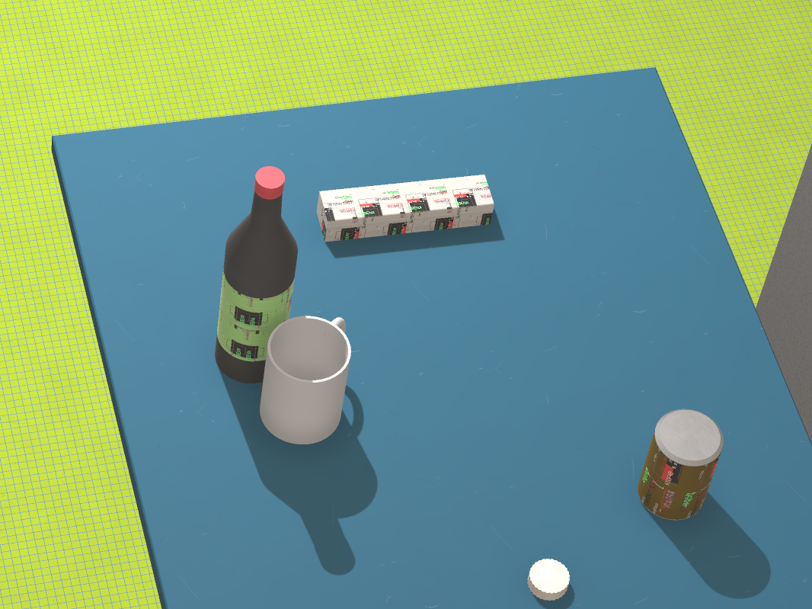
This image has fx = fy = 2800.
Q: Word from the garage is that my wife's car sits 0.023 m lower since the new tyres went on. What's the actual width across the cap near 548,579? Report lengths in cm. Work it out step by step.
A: Distance: about 294.5 cm
Edges: (529, 574), (567, 585)
Size in pixels = sqrt((567 - 529)^2 + (585 - 574)^2) = 40 px
True size = distance * size in pixels / focal length = 294.5 * 40 / 2800 = 4.2 cm
